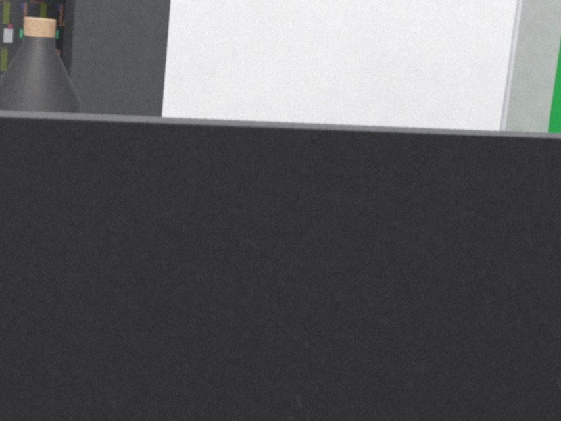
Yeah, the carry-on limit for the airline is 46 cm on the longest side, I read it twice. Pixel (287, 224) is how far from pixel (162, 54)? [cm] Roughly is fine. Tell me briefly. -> About 385 cm, straight-line.
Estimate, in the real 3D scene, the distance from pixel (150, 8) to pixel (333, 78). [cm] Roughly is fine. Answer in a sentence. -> They're about 355 cm apart.
